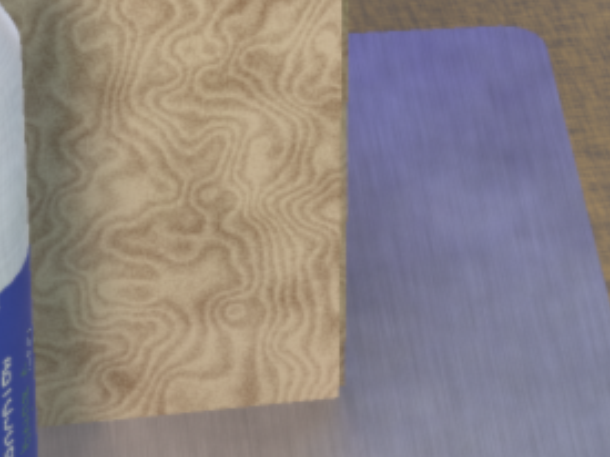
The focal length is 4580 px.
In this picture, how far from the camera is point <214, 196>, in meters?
1.64
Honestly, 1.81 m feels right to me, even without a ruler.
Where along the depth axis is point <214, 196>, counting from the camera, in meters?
1.64
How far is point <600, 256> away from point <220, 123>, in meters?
0.22
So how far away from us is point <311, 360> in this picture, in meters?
1.69
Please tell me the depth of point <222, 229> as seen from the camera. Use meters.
1.65
